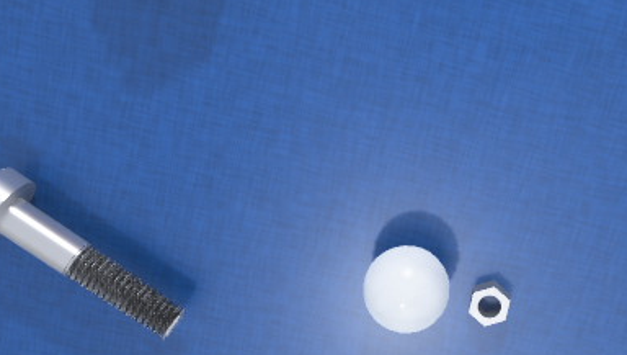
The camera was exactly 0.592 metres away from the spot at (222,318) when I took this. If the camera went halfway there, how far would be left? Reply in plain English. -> That comes to 0.296 metres.
